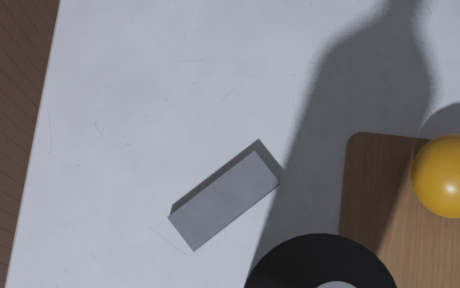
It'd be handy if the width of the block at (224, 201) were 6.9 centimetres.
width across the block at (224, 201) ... 3.4 centimetres
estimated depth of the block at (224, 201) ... 73.6 centimetres
